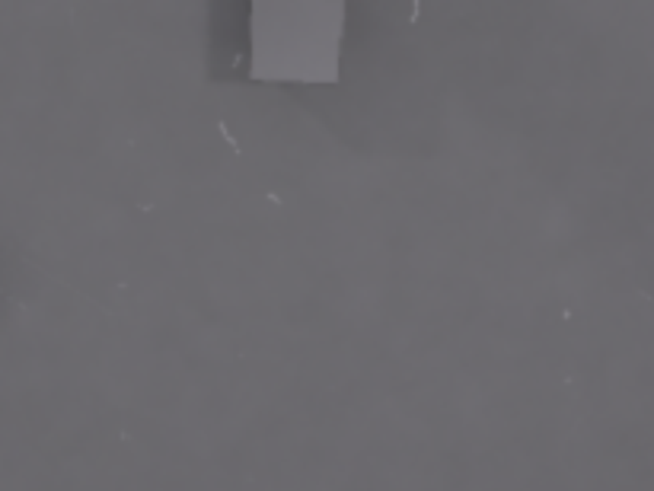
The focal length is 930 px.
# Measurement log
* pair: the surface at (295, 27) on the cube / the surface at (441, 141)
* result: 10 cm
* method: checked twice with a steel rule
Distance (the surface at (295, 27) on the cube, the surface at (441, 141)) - 10 cm
